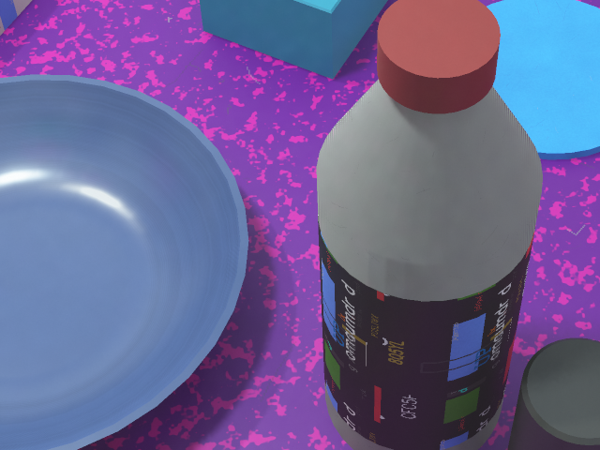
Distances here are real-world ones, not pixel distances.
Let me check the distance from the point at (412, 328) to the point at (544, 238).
It's about 14.6 centimetres.

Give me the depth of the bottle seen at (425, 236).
Close to 34.4 centimetres.

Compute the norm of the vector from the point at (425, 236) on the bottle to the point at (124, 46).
The distance is about 26.5 centimetres.

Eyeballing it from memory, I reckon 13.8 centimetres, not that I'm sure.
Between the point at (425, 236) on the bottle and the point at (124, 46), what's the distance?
Around 26.5 centimetres.

